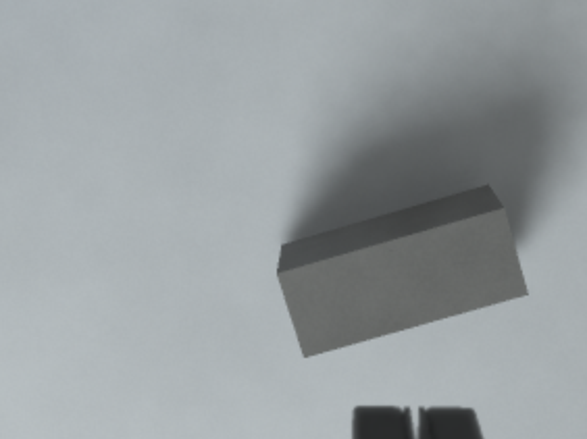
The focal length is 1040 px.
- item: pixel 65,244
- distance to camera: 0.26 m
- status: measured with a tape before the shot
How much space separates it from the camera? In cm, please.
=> 26 cm
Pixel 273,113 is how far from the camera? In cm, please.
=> 25 cm
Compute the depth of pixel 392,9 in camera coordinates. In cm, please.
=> 24.2 cm
